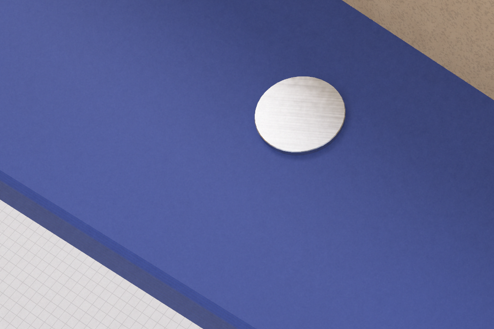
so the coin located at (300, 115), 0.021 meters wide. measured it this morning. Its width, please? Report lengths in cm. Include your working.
Real size = 2.1 cm (as stated)
Answer: 2.1 cm
